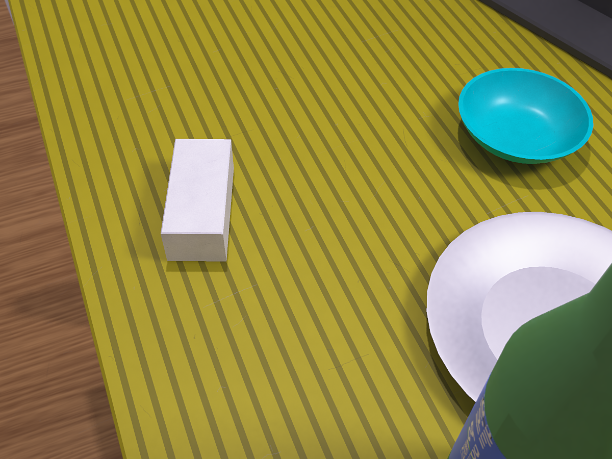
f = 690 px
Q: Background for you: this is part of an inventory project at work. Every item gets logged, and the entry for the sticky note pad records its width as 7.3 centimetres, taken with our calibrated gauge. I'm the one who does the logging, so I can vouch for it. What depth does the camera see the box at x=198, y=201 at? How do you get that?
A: Physical size ≈ 3.9 cm
Endpoints: (166, 197), (230, 202)
Apparent size = √((230 − 166)² + (202 − 197)²) = 64 px
Depth = focal length × physical size / apparent size = 690 × 3.9 / 64 = 42.0 cm
